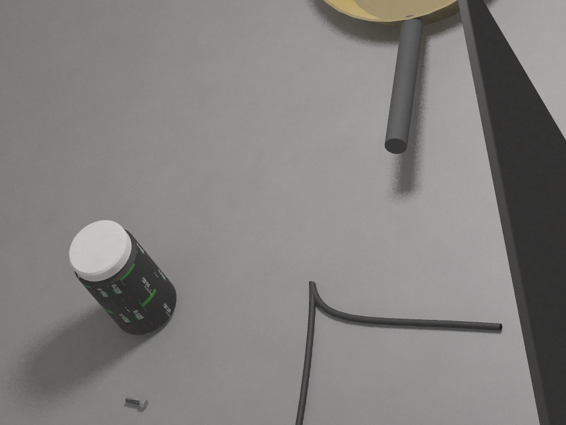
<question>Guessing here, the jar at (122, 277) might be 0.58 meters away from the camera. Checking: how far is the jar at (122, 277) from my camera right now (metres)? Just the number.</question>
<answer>3.16</answer>
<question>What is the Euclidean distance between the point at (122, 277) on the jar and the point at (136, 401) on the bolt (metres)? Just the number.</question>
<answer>0.13</answer>
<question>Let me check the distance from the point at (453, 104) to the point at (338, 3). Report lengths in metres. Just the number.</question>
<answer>0.18</answer>
